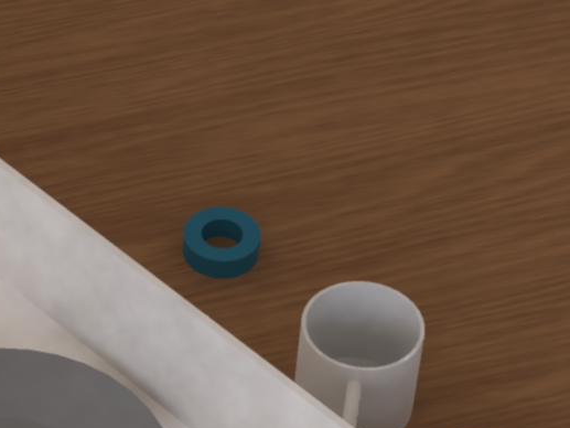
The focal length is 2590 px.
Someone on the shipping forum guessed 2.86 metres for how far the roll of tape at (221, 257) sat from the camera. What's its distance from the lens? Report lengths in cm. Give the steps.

Actual size: about 5.8 cm
Endpoints: (183, 239), (259, 246)
Size in pixels = sqrt((259 - 183)^2 + (246 - 239)^2) = 76 px
Distance = focal length * actual size / size in pixels = 2590 * 5.8 / 76 = 197.7 cm
